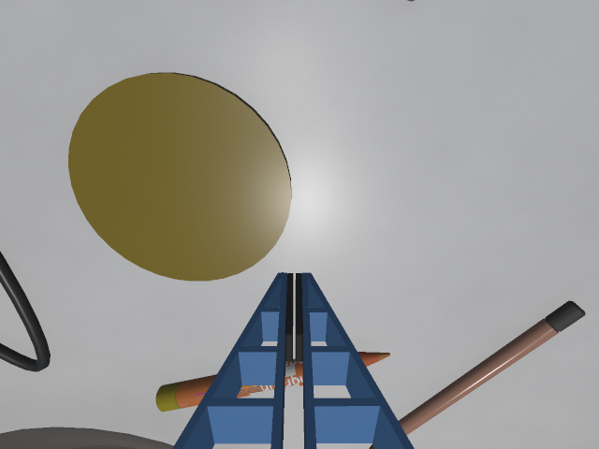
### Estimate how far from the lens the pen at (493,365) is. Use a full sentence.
Relative to the camera, the pen at (493,365) sits at a depth of 6.9 in.

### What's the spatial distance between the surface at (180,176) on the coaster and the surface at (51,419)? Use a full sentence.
A straight line from the surface at (180,176) on the coaster to the surface at (51,419) would be 7.7 in long.

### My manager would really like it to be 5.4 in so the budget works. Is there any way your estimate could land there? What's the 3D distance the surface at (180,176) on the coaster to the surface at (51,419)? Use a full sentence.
Measured in 3D, the distance from the surface at (180,176) on the coaster to the surface at (51,419) is 7.7 in.

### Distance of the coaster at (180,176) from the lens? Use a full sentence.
Seen from the camera, the coaster at (180,176) lies at a depth of 5.3 in.

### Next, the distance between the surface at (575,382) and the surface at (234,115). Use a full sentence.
The segment joining the surface at (575,382) and the surface at (234,115) has a length of 9 in.

